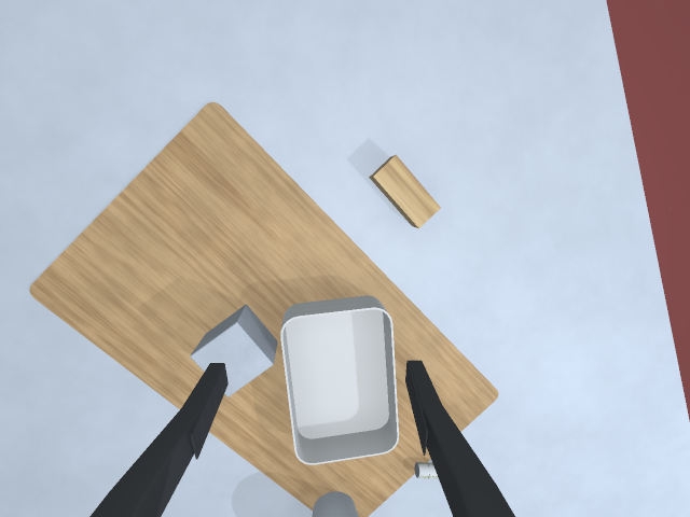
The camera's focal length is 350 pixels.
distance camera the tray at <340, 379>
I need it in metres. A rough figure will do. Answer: 0.43 m
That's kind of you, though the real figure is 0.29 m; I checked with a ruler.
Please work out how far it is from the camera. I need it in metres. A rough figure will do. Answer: 0.29 m
